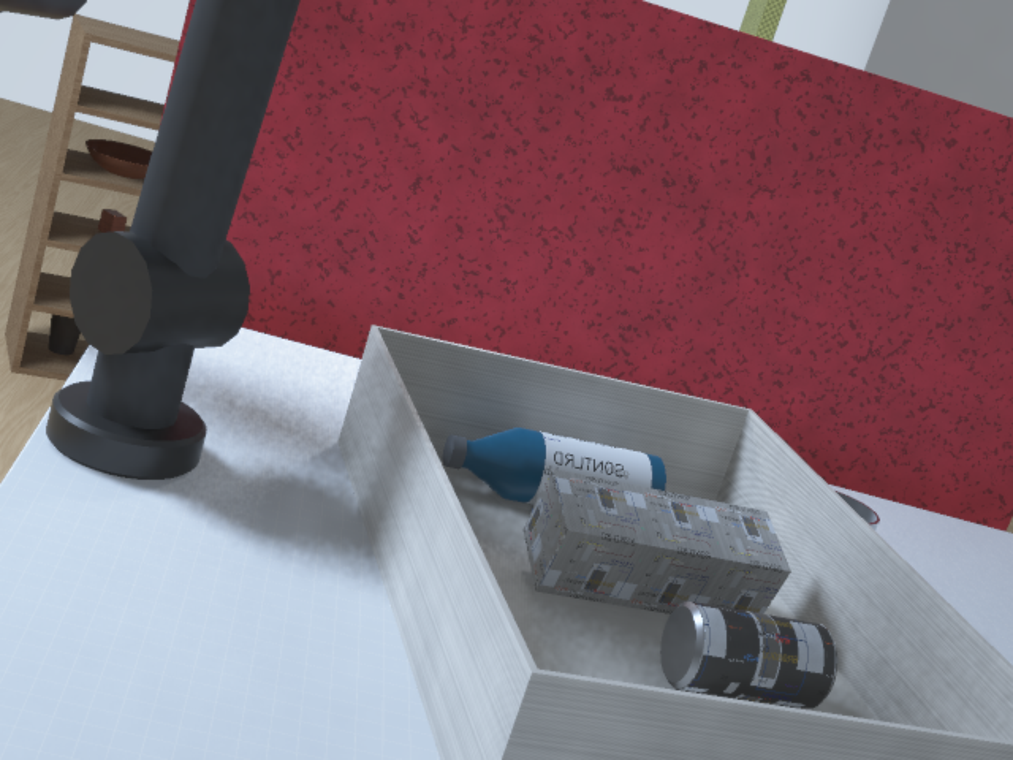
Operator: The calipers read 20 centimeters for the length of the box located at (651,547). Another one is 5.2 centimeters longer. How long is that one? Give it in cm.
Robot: 25.2 centimeters.
